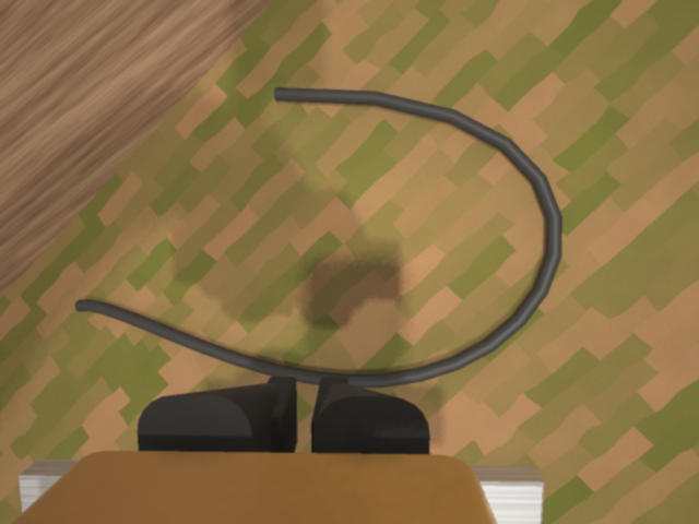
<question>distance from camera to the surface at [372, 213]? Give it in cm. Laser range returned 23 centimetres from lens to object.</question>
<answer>The z-distance from the camera to the surface at [372, 213] is 23 centimetres.</answer>
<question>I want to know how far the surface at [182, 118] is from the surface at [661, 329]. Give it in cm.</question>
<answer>Straight-line distance, the surface at [182, 118] to the surface at [661, 329]: 25.9 centimetres.</answer>
